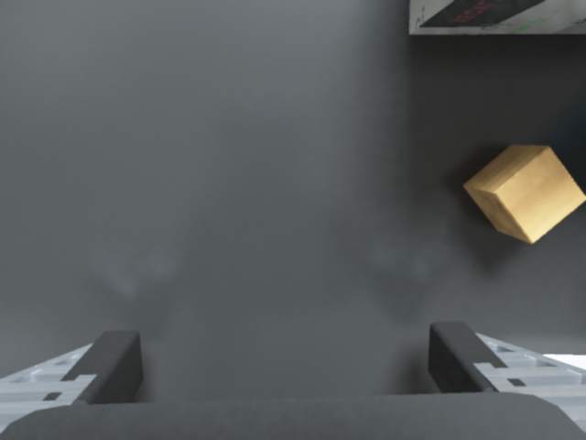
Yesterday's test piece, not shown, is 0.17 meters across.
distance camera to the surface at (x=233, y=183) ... 0.112 meters.
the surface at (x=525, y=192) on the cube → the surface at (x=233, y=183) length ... 0.069 meters.
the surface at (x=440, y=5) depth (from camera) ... 0.088 meters.
